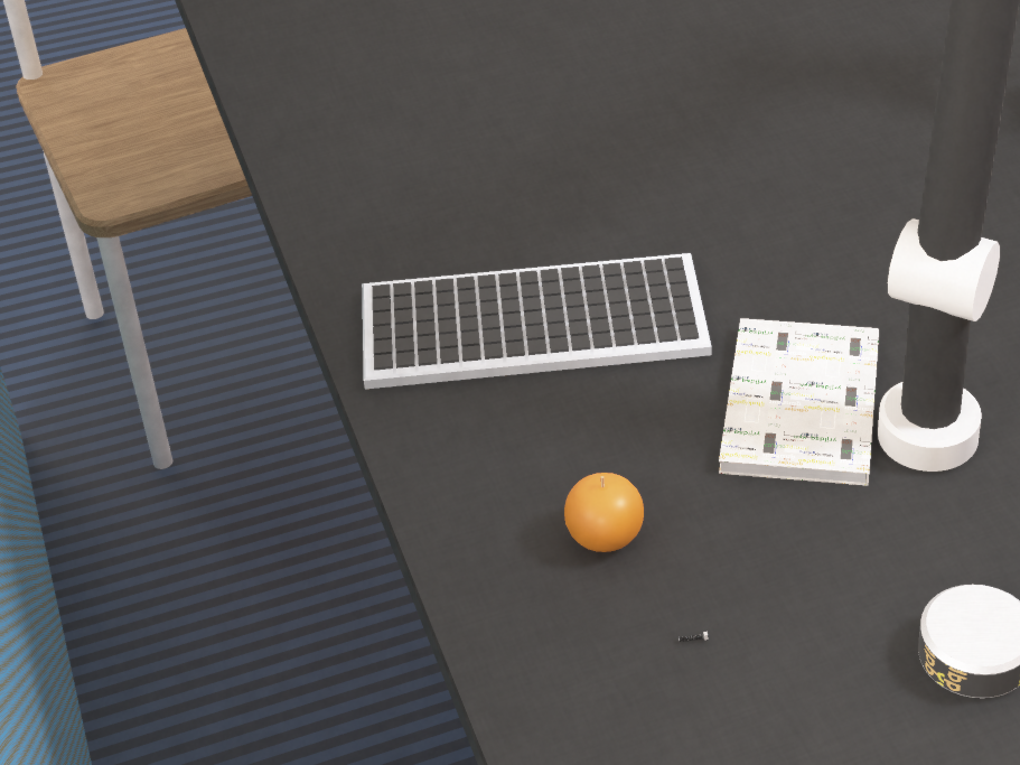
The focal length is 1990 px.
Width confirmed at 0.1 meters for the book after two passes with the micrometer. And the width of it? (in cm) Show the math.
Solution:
True span ~ 10.0 cm, as given
No estimate is needed, so the answer is 10.0 cm.
